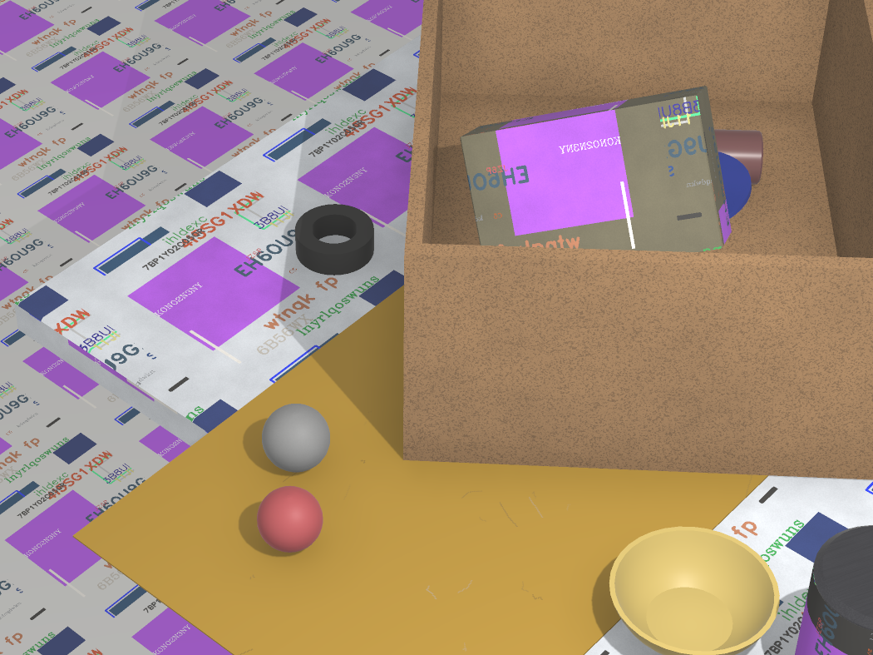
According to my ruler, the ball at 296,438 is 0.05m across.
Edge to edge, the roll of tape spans 0.07m.
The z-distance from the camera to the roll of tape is 1.7m.
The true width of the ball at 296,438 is 0.05m.
